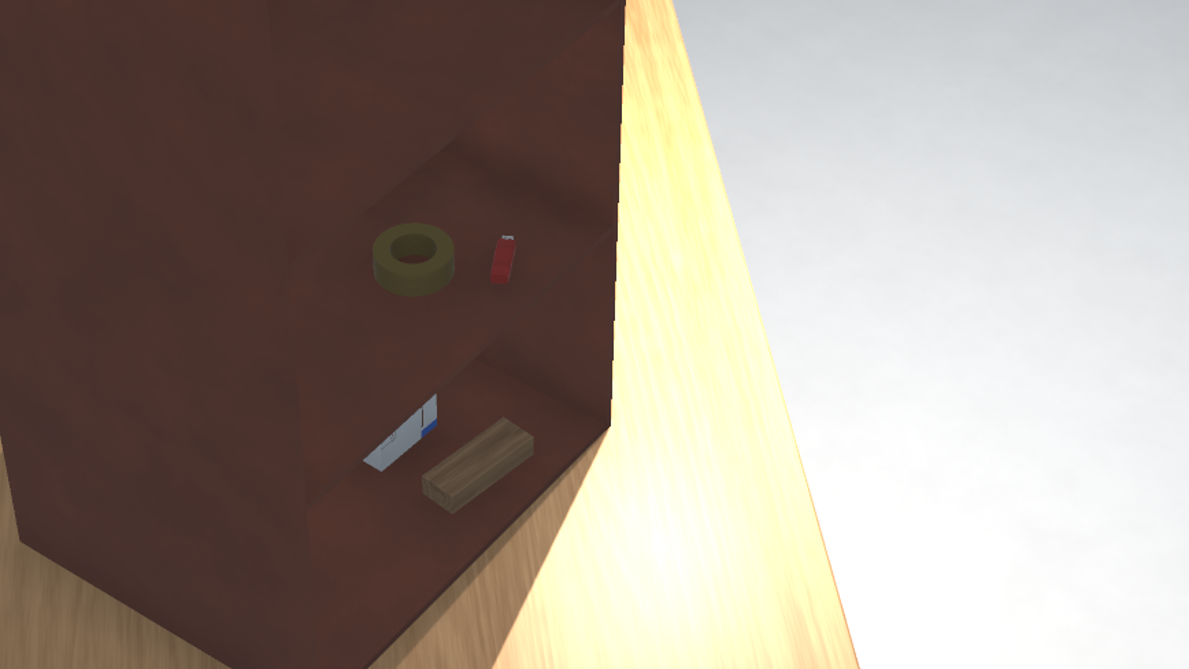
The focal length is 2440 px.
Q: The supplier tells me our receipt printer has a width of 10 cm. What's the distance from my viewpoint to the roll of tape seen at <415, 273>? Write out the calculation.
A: Actual size ≈ 5.4 cm
Endpoints: (373, 259), (454, 259)
Size in pixels = 454 - 373 = 81 px
Depth = focal length · actual size / size in pixels = 2440 · 5.4 / 81 = 162.7 cm
